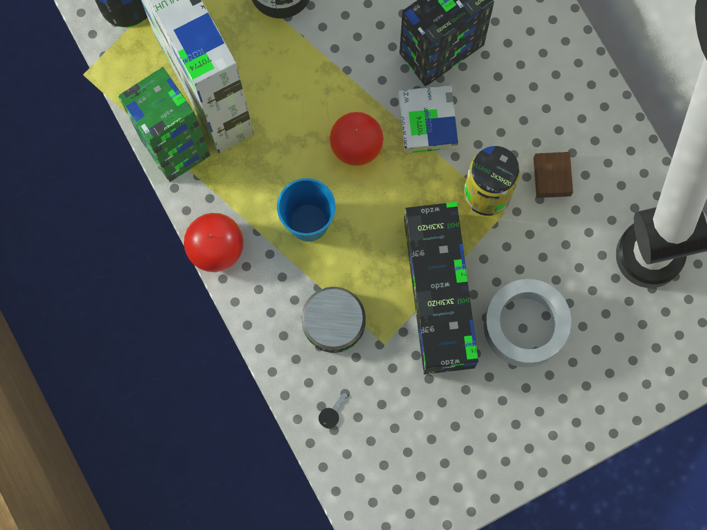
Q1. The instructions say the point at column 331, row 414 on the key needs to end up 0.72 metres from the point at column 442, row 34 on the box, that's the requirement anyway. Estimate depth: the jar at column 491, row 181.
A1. The camera is 1.97 metres from the jar at column 491, row 181.

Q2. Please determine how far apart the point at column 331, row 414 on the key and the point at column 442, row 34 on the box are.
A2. My estimate is 0.52 metres.

